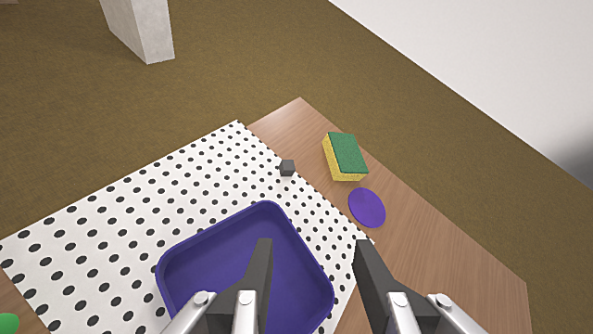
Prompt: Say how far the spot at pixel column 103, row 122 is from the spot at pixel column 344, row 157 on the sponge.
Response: 145.3 cm

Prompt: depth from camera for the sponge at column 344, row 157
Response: 44.7 cm

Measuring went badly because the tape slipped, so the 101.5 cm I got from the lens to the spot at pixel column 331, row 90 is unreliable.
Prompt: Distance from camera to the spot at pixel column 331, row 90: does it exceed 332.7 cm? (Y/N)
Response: N

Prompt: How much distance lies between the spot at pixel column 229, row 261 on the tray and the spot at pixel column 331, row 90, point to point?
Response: 221.2 cm

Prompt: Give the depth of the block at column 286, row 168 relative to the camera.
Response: 39.6 cm

